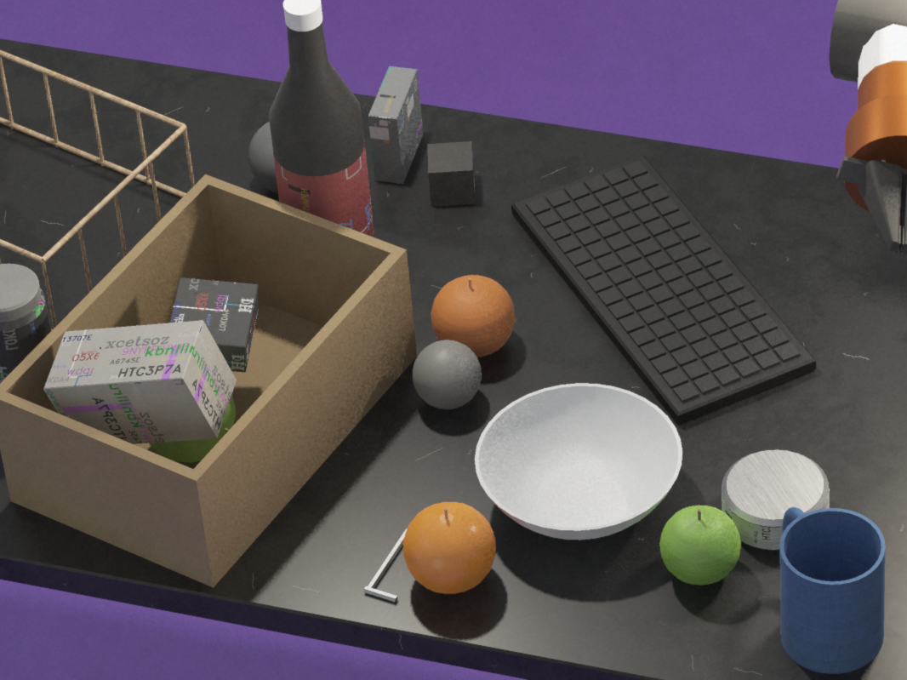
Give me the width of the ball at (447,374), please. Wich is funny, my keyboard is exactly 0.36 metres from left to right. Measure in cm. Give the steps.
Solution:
Distance from the camera ≈ 318.7 cm
Edges: (413, 374), (481, 374)
Size in pixels = 481 - 413 = 68 px
Focal length ≈ 3900 px
Actual size = distance from the camera · size in pixels / focal length = 318.7 · 68 / 3900 = 5.6 cm
